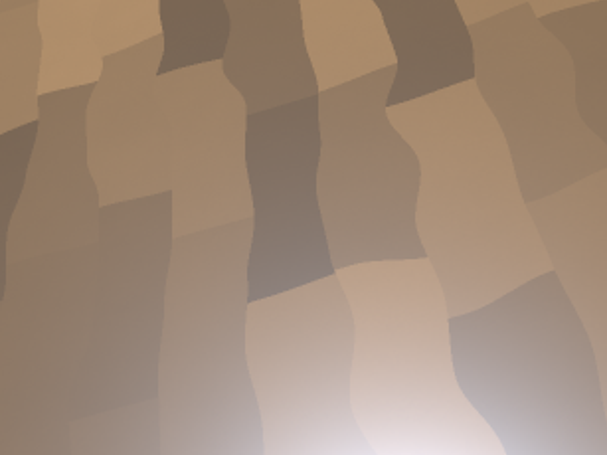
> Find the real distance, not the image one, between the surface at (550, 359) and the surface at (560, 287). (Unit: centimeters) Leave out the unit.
1.4
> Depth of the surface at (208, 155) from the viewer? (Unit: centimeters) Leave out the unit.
21.9
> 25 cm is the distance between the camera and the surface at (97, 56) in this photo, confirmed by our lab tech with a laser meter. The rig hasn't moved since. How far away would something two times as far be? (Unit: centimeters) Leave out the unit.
50
